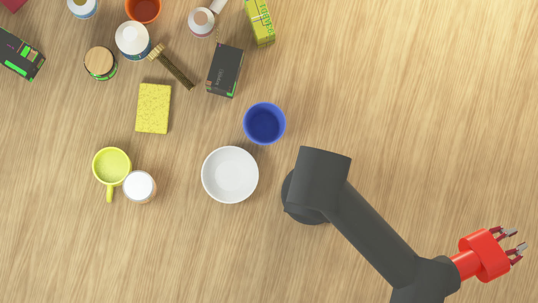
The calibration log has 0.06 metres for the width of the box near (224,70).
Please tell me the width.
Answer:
The box near (224,70) measures 0.06 metres across.
